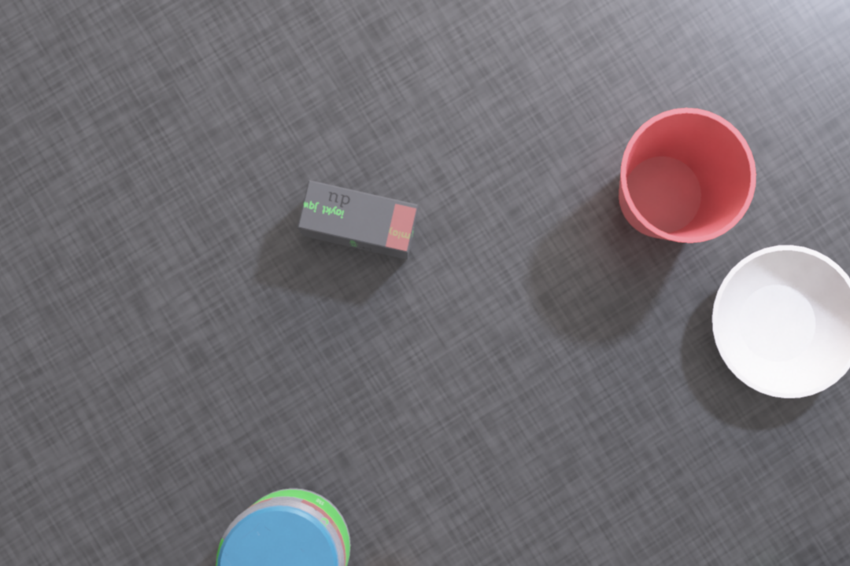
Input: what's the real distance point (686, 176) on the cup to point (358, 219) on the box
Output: 23.1 centimetres
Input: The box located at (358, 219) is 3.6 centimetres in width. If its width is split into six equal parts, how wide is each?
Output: 0.6 centimetres
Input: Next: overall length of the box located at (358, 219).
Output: 7.4 centimetres
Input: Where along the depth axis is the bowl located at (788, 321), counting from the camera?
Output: 91.8 centimetres
